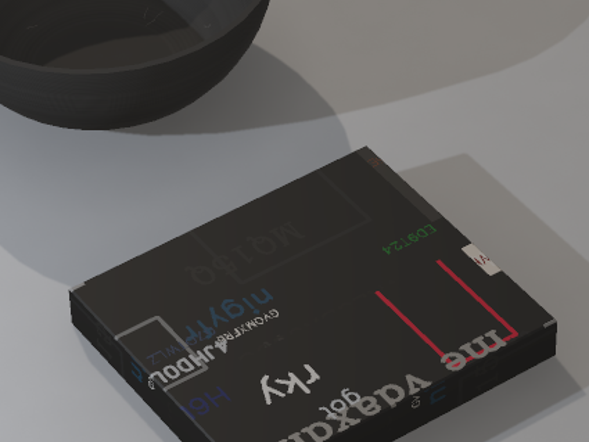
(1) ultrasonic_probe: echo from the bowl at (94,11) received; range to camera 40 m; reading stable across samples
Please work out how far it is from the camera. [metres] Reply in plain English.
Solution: I think there's been a mix-up: it looks like 1.41 m, not 40 m.
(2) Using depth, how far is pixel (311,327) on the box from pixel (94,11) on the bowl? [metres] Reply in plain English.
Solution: About 0.24 m apart.
